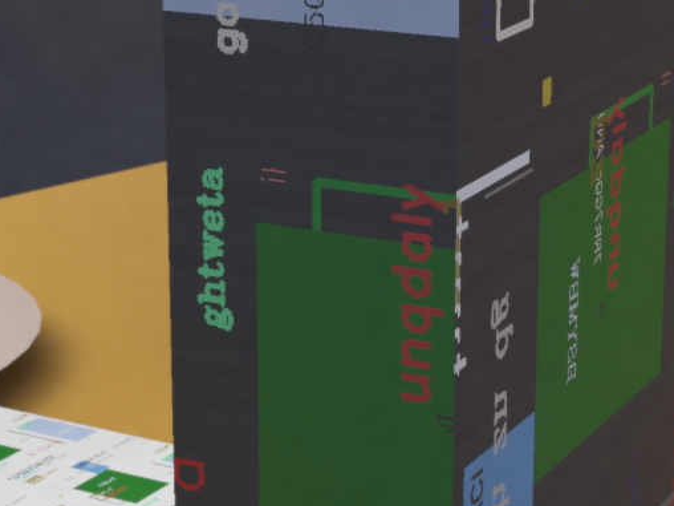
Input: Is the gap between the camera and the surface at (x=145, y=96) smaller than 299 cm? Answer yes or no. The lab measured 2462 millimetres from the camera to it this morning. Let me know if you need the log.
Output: Yes.
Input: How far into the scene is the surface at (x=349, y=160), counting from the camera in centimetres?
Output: Depth: 31.3 cm.
